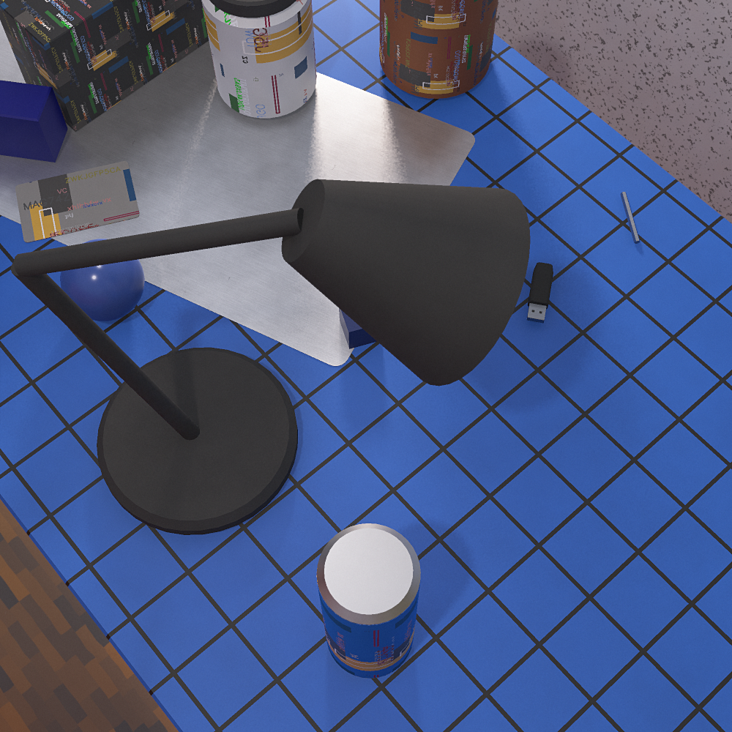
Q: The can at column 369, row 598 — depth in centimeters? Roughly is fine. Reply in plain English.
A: Estimated at 56 cm.
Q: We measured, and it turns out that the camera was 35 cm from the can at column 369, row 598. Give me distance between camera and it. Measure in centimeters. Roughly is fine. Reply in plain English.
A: The stated value is 35 cm.
